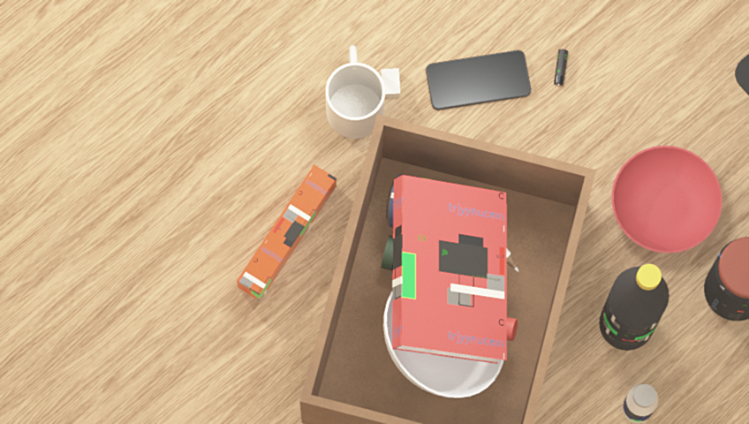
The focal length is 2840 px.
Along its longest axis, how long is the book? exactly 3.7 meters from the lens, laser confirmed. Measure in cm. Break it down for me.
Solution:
Distance from the camera = 370.0 cm (your figure)
Endpoints: (449, 183), (449, 356)
Size in the image = 356 - 183 = 173 px
Real size = distance from the camera * size in the image / focal length = 370.0 * 173 / 2840 = 22.5 cm
